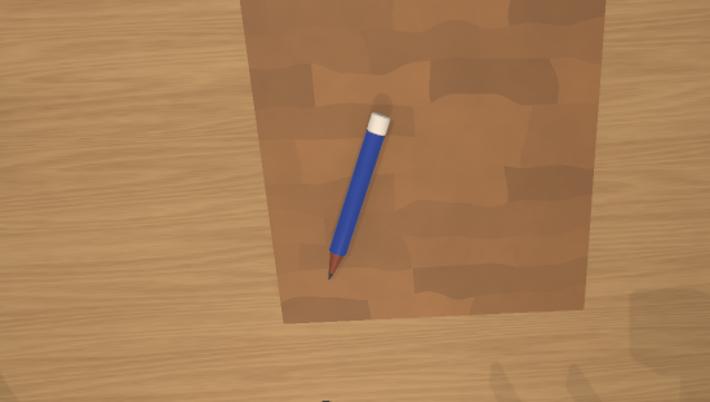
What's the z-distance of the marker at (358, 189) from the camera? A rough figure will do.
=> ~38 centimeters
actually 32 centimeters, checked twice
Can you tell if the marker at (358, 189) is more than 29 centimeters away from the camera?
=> yes
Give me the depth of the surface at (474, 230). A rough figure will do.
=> ~33 centimeters
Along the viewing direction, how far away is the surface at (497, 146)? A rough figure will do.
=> ~31 centimeters
